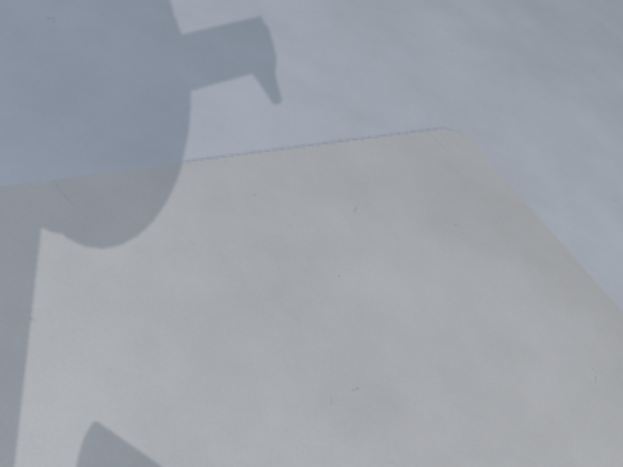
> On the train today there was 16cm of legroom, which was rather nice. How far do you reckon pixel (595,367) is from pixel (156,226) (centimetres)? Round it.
Around 17cm.
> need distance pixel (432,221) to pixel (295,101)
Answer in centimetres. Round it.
Around 8cm.
